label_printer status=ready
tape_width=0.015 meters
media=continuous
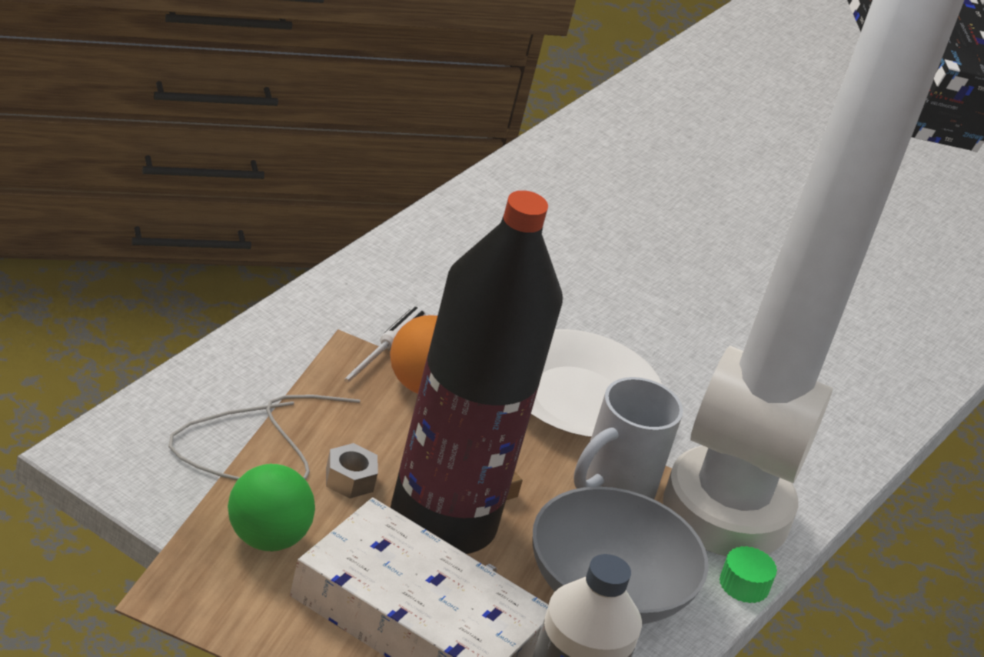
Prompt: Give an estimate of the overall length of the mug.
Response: I make the mug about 0.09 meters.

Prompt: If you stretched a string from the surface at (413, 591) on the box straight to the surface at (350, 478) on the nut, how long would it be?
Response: I'd say 0.15 meters.

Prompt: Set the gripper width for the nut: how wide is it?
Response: 0.04 meters or so.

